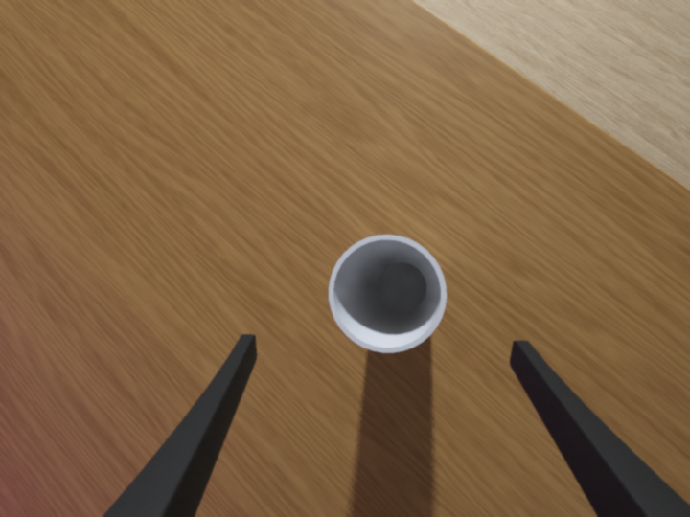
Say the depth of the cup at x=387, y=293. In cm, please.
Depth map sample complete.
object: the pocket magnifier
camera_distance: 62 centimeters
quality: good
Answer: 33.2 cm
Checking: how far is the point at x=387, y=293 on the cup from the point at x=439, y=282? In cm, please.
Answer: 11.5 cm
